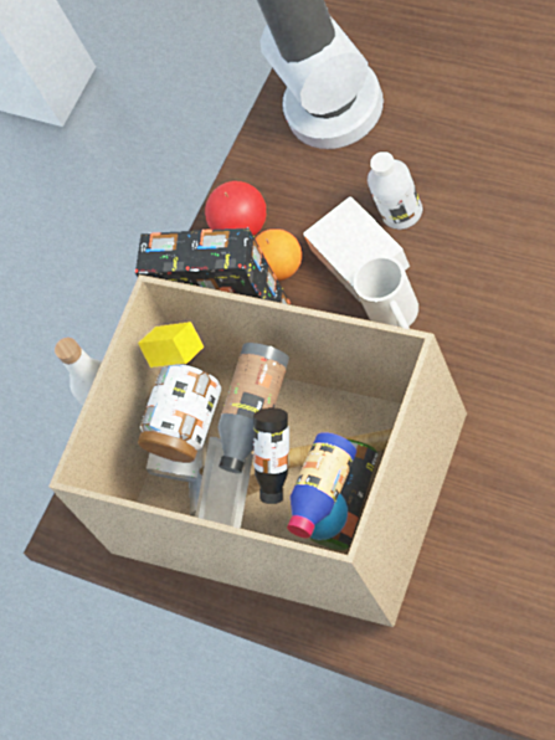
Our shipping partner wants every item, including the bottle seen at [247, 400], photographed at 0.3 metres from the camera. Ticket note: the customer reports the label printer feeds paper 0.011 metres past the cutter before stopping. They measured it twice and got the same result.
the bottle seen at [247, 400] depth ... 2.3 metres
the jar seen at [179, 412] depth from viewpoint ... 2.3 metres
